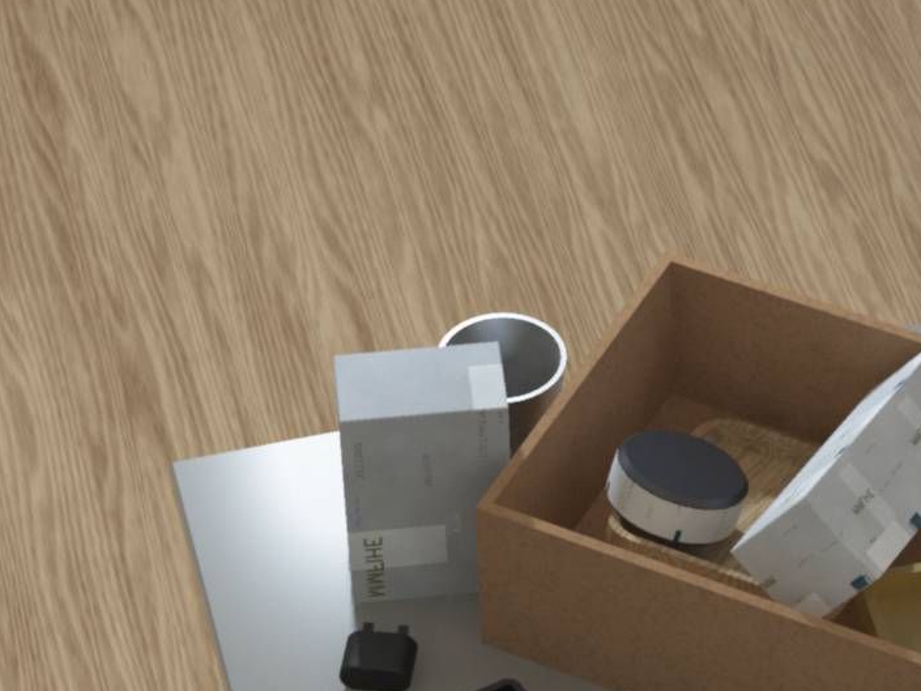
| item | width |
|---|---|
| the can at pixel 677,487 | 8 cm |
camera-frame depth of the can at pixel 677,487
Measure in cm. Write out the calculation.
Real size ≈ 8.0 cm (from the question)
Edge pixels: (612, 466), (741, 509)
Size in pixels = sqrt((741 - 612)^2 + (509 - 466)^2) = 136 px
Focal length ≈ 4290 px
Depth = focal length * real size / size in pixels = 4290 * 8.0 / 136 = 252.4 cm
